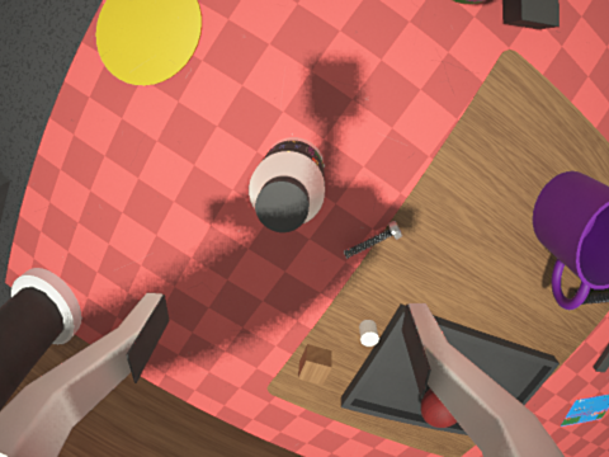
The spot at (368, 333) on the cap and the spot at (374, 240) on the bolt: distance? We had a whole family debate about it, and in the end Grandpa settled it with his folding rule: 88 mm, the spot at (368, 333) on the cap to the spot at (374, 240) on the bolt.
88 mm.
